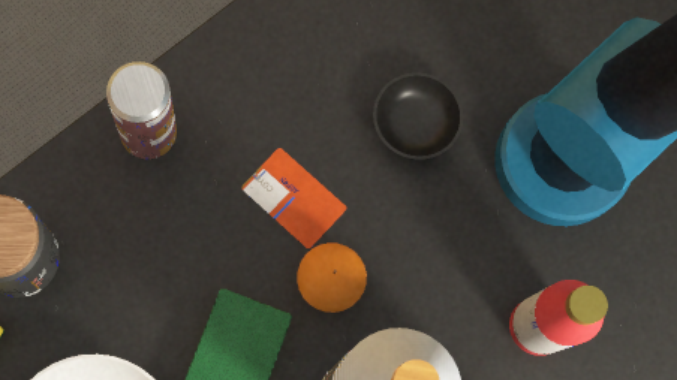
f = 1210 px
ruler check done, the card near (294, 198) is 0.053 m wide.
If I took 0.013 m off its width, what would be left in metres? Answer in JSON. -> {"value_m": 0.04}
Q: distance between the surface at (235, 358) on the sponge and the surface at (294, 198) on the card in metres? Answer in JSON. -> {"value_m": 0.161}
